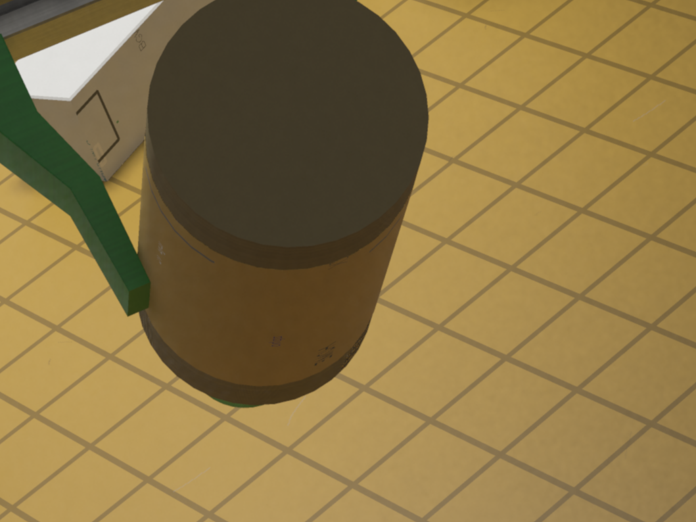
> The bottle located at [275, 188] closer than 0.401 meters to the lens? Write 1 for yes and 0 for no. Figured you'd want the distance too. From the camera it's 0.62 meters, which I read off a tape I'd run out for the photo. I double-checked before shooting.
0
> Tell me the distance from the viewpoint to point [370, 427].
~1.008 meters
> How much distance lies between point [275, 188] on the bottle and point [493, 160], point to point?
~0.494 meters
